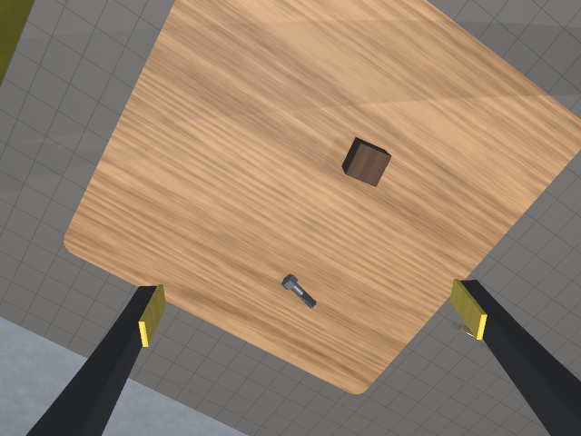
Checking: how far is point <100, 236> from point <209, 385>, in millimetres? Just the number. 230
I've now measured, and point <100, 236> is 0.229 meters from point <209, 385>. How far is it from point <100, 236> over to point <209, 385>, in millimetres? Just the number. 229
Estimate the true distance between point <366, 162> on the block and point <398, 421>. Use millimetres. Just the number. 363
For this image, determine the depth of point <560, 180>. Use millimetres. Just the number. 417
